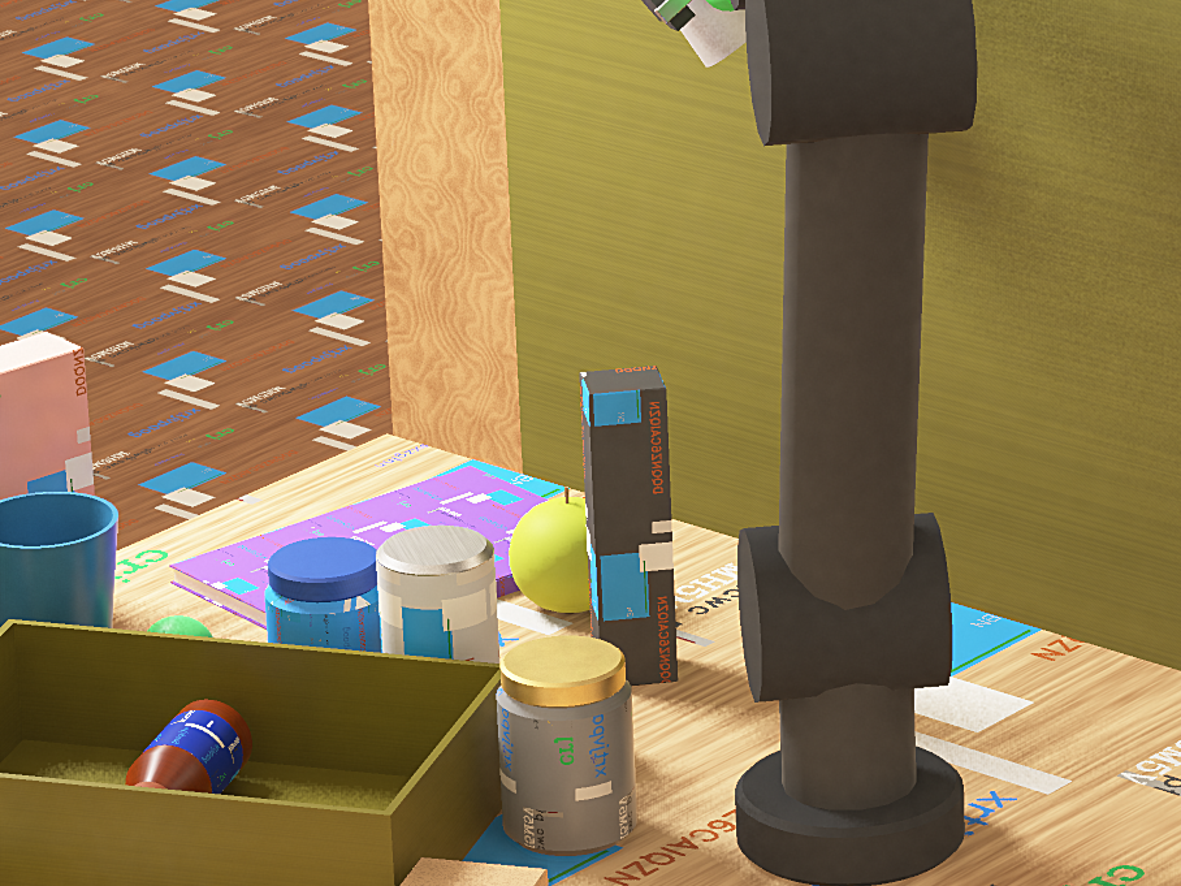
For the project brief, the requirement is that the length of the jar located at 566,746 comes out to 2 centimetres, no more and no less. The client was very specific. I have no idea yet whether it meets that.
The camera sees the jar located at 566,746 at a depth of 337 centimetres.
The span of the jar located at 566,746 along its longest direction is 12 centimetres.
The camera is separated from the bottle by 343 centimetres.
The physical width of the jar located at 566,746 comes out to 7 centimetres.
